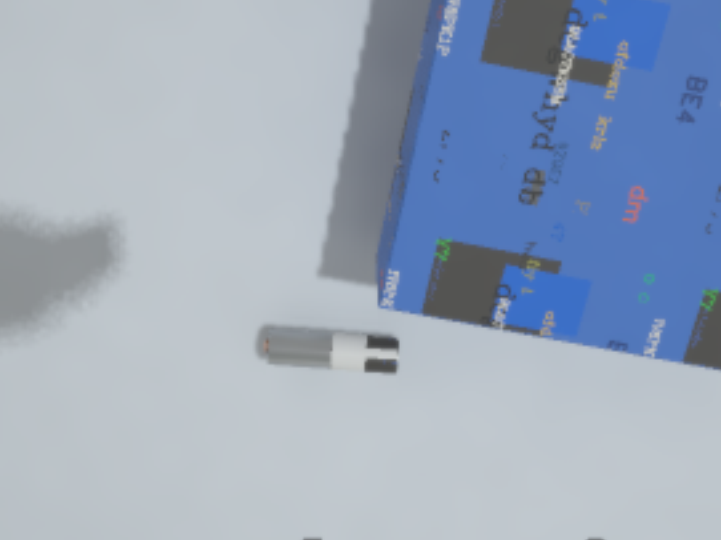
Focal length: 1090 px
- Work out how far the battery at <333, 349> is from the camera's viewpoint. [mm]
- 416 mm
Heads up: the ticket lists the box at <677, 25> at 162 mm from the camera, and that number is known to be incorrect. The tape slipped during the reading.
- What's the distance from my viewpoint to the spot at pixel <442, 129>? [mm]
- 345 mm
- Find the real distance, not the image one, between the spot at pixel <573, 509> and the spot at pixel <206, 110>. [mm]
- 221 mm
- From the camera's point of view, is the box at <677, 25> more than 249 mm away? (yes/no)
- yes
